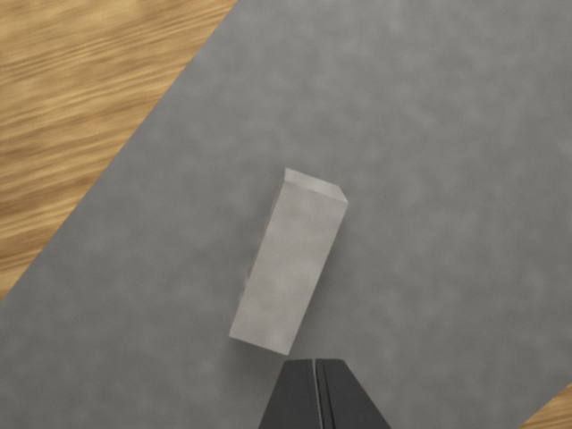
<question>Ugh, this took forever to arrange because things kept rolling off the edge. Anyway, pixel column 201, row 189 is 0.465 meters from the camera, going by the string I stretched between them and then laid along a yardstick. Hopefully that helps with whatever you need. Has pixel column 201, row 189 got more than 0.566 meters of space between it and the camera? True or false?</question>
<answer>false</answer>
